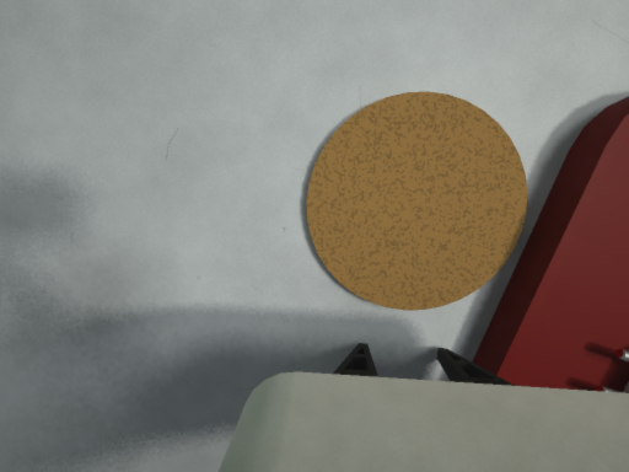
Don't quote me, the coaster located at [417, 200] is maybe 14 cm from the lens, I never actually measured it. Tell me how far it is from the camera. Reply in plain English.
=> Measured from the camera, the coaster located at [417, 200] is 13.9 cm away.
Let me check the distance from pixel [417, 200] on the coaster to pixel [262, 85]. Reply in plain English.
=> Pixel [417, 200] on the coaster and pixel [262, 85] are 8.6 cm apart.
